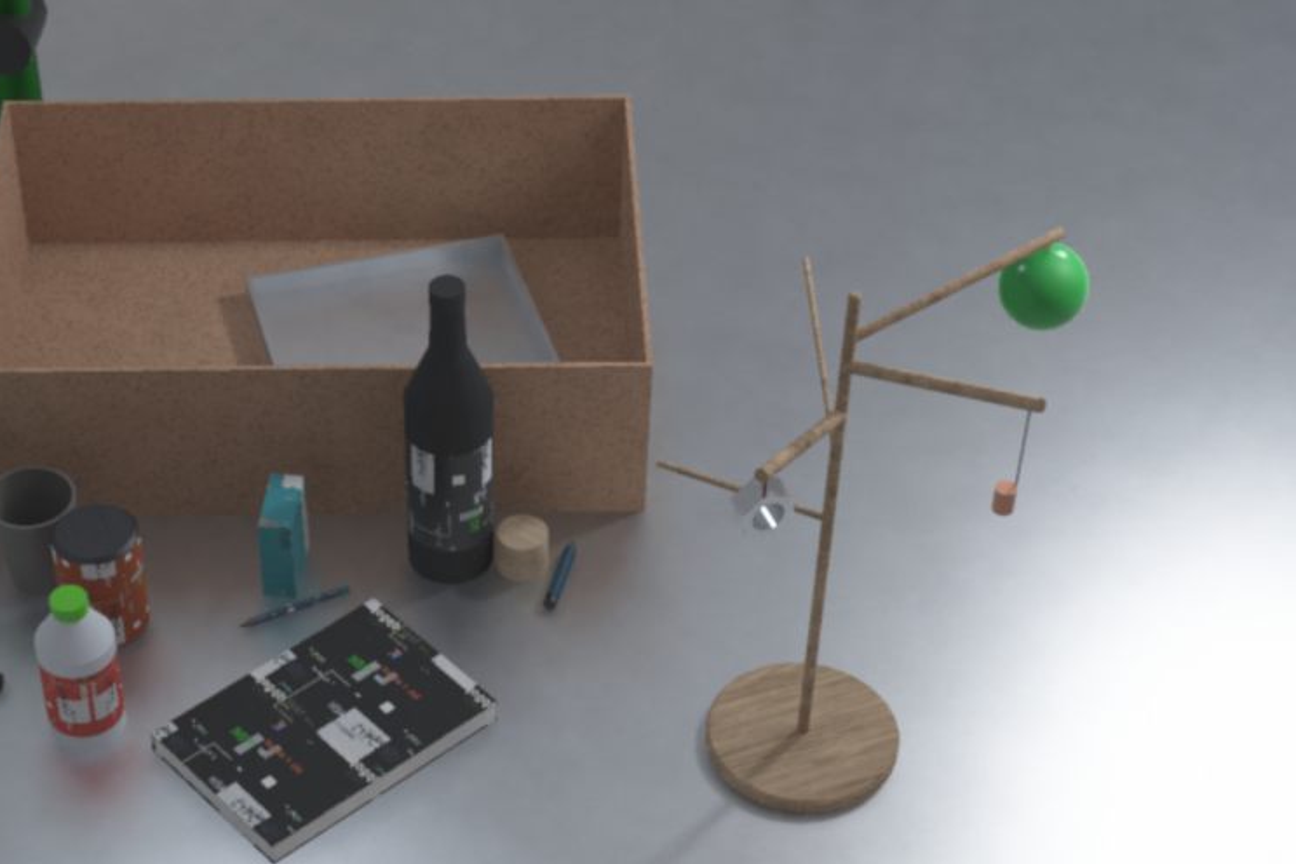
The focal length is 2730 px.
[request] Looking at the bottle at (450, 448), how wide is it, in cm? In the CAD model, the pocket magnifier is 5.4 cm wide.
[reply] 7 cm.
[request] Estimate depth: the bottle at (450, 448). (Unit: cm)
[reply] 228 cm.
